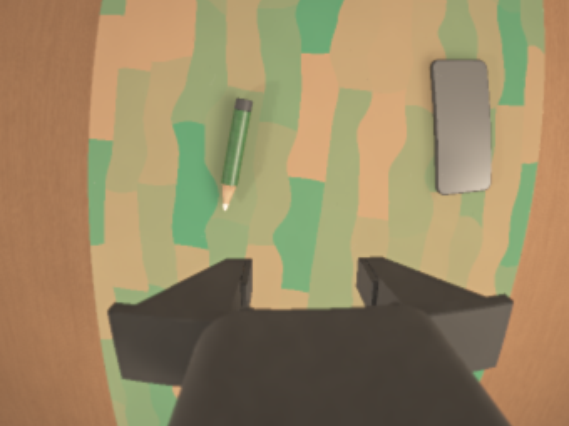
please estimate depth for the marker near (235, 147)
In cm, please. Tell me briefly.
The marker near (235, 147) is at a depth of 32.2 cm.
Based on your figure, 32.2 cm.
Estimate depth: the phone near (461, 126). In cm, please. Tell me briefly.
Depth: 32.5 cm.
